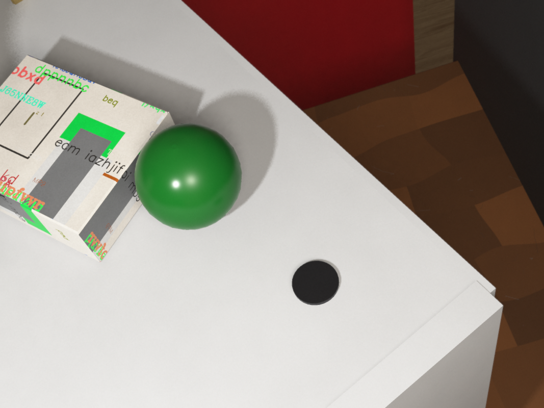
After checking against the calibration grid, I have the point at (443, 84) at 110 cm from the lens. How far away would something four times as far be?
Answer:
440 cm
